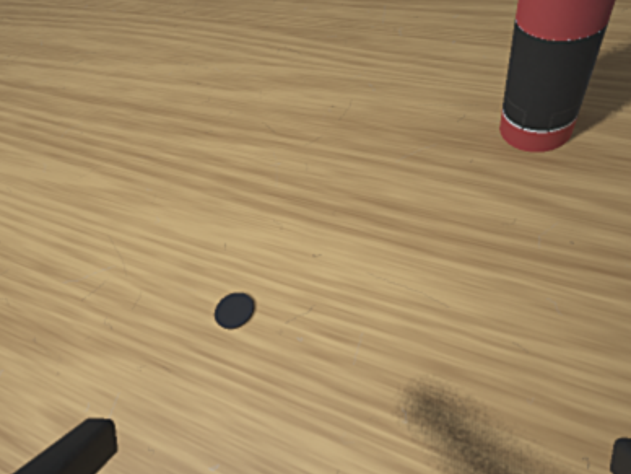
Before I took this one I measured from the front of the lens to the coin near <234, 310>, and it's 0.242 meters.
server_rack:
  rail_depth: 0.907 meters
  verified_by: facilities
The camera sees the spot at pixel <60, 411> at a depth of 0.235 meters.
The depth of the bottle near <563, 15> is 0.195 meters.
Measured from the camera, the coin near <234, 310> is 0.242 meters away.
